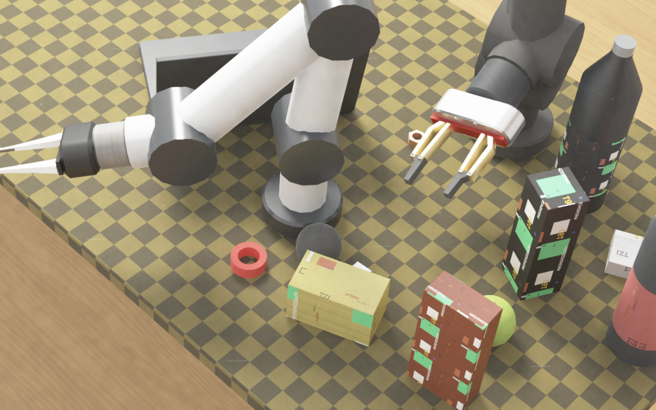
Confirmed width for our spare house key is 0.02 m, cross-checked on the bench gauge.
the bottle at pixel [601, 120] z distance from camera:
1.74 m
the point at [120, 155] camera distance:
1.66 m
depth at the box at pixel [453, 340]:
1.55 m
